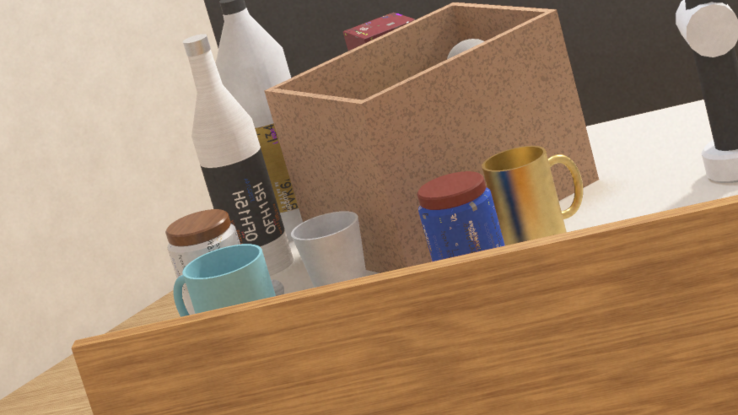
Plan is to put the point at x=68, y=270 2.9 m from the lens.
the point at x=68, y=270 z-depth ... 5.5 m
